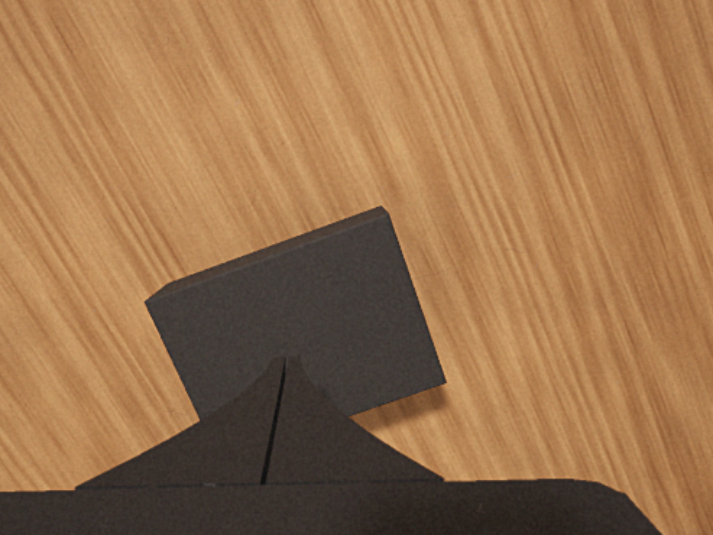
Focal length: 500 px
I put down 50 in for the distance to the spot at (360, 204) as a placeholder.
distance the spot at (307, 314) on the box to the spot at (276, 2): 4.4 in
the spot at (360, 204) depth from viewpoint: 7.6 in
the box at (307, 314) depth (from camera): 6.9 in
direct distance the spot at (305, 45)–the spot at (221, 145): 1.9 in
